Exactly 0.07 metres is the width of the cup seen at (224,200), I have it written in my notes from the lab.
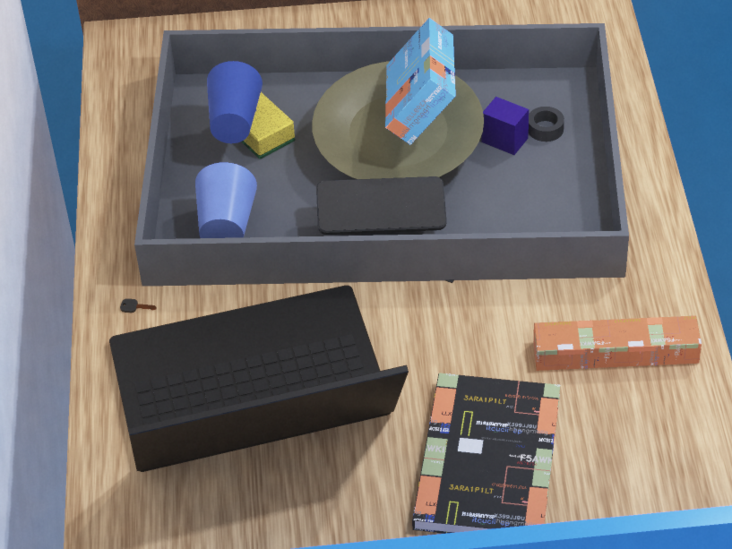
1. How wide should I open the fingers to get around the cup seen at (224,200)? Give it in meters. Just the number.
0.07
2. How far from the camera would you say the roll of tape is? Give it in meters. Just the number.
2.53
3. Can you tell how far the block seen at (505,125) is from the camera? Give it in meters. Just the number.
2.46
